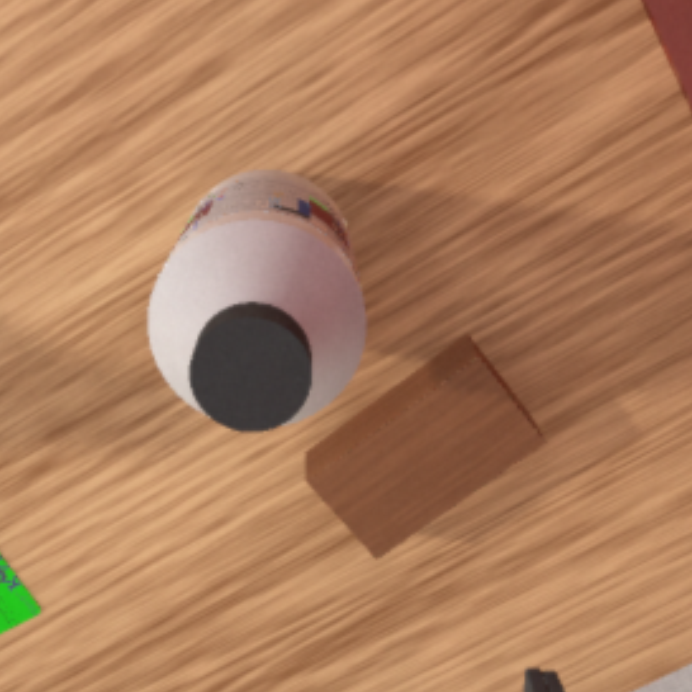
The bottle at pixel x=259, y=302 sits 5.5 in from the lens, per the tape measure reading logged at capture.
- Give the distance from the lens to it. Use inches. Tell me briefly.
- 5.5 in from the camera.
